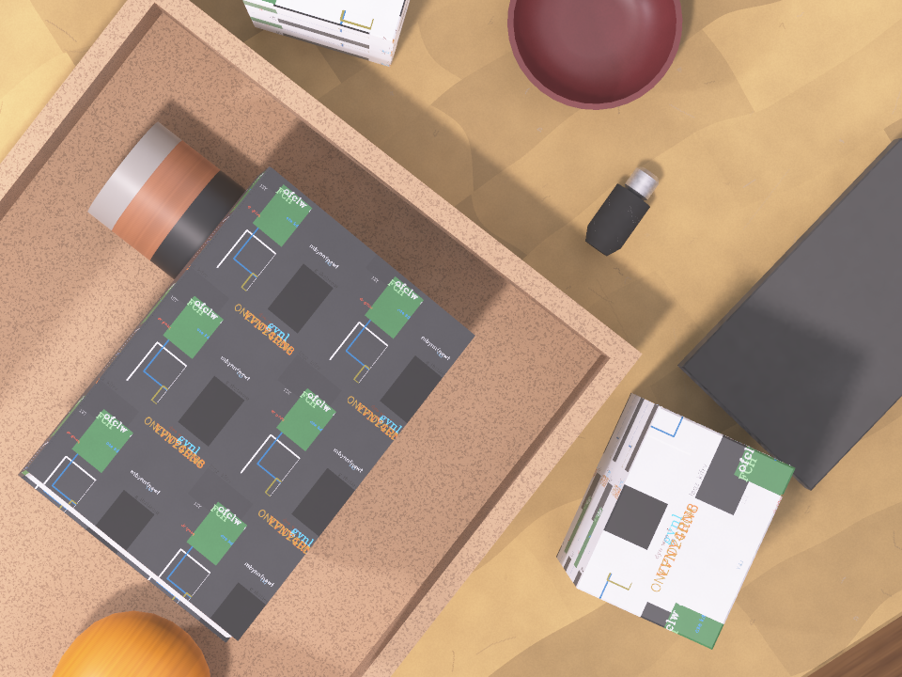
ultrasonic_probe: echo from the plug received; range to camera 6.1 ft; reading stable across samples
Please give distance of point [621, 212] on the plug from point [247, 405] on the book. 0.7 ft.
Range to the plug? 6.1 ft.
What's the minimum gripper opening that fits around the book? 0.4 ft.
